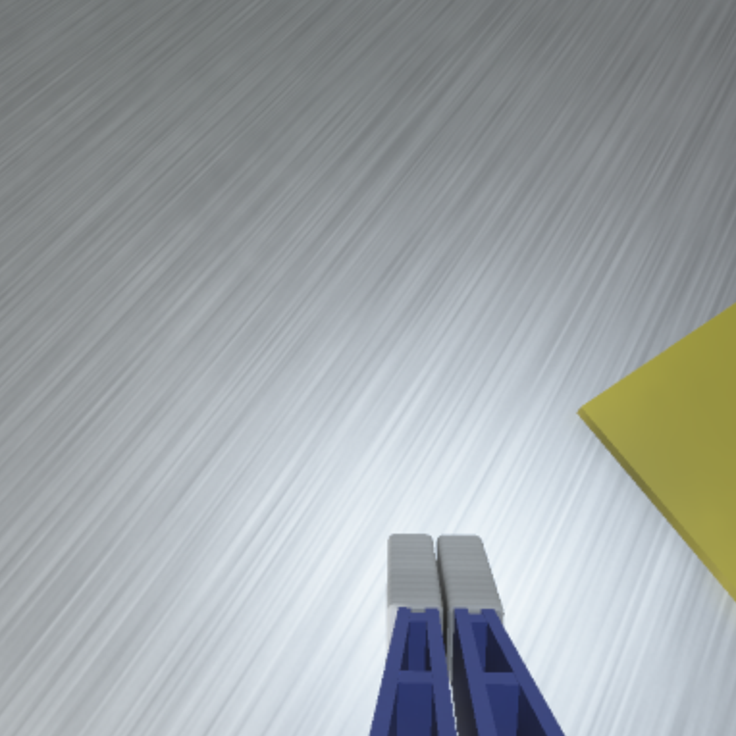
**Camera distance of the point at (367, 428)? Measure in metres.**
0.137

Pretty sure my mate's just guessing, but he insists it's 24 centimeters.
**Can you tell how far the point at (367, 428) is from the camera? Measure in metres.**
0.137

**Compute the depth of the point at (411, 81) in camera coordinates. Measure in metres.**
0.185

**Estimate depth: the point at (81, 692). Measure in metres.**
0.118

